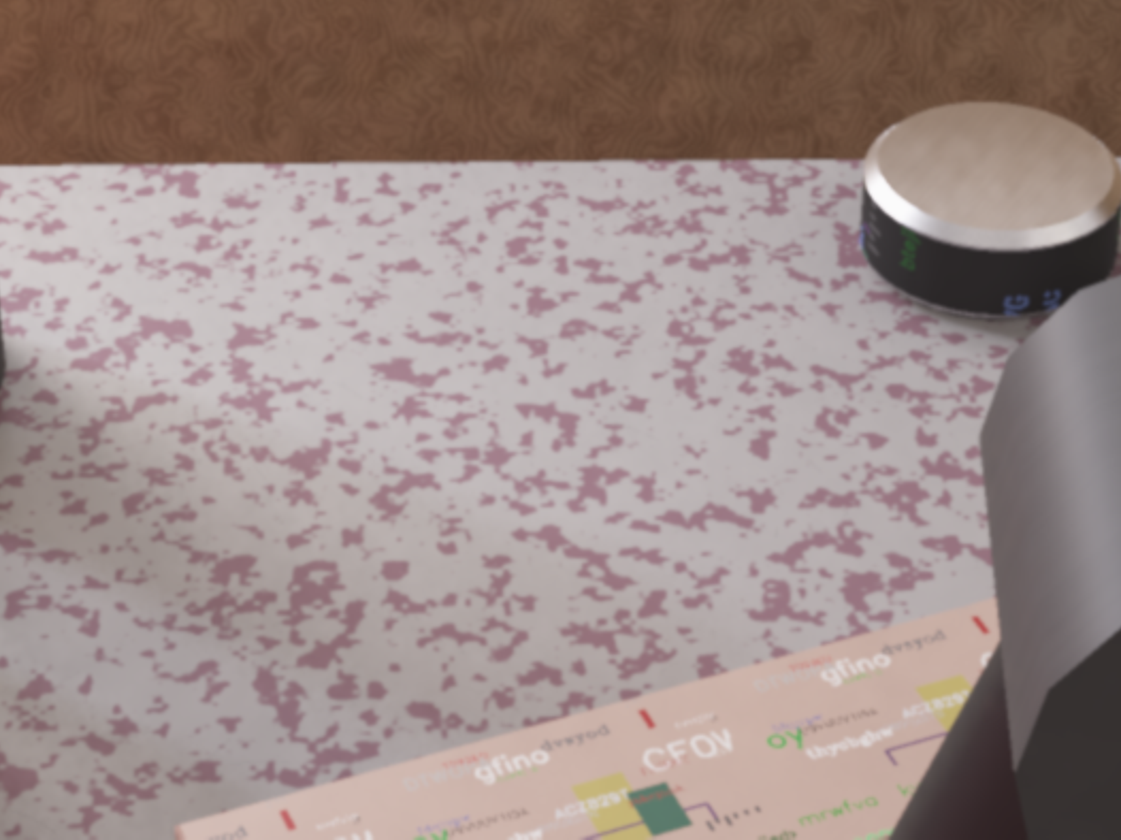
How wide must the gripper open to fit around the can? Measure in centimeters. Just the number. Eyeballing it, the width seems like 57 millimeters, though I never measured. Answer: 8.3
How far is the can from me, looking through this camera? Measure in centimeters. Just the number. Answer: 112.4
